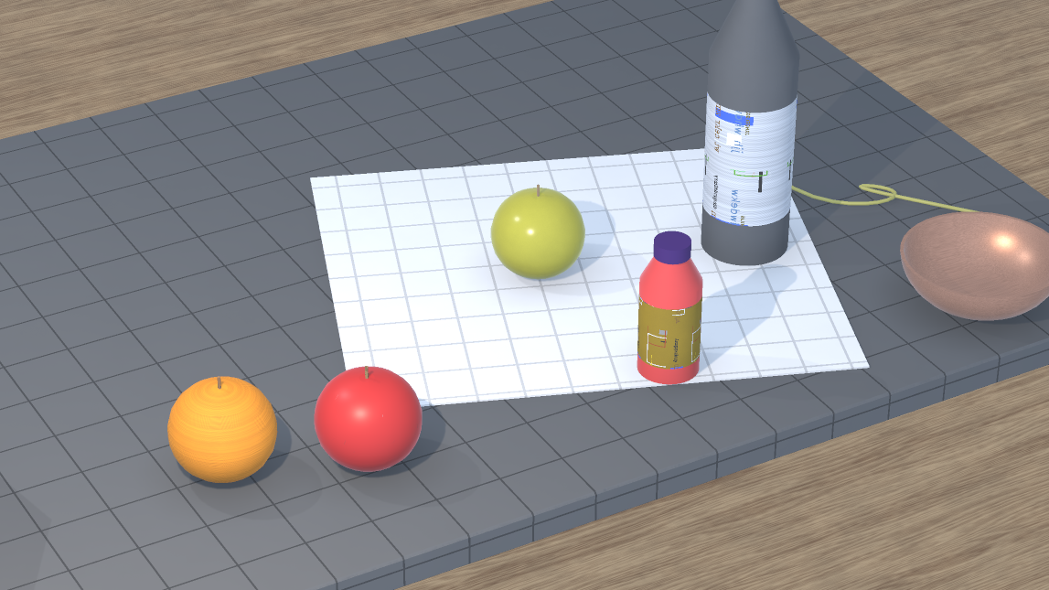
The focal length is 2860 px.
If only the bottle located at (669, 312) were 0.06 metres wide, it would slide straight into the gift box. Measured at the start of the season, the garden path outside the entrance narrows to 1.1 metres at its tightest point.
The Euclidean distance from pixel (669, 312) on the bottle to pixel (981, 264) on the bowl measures 0.33 metres.
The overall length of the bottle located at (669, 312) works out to 0.13 metres.
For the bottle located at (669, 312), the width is 0.05 metres.
